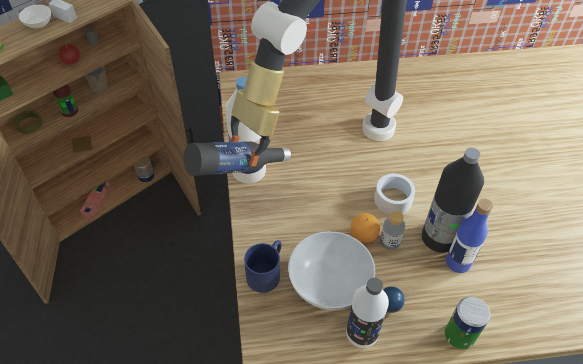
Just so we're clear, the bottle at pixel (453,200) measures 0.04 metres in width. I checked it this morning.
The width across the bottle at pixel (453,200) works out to 0.04 metres.
